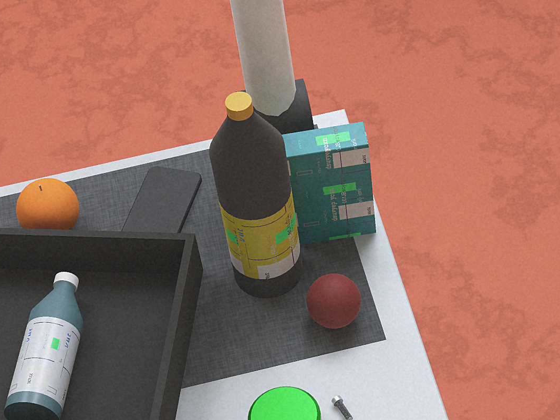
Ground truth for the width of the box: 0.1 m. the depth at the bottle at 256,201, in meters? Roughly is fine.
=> The camera is 1.8 m from the bottle at 256,201.
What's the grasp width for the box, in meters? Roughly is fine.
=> It's 0.1 m.
